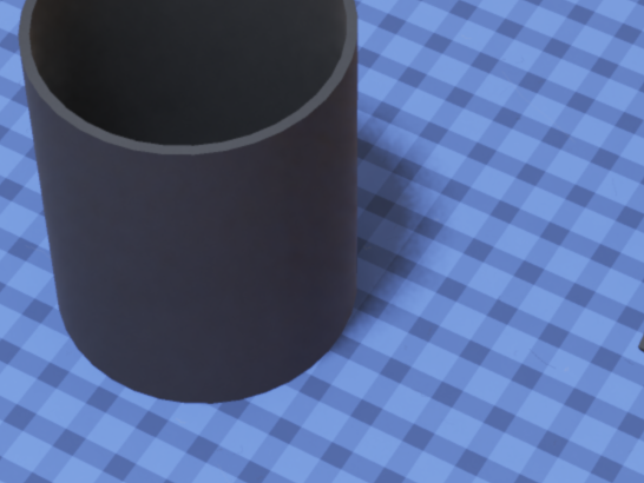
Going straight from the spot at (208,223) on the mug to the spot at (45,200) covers 2.4 inches.
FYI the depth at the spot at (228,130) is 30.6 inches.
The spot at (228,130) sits 30.6 inches from the camera.
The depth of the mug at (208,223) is 26.5 inches.
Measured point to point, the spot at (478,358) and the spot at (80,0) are 6.2 inches apart.
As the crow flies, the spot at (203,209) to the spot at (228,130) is 4.4 inches.
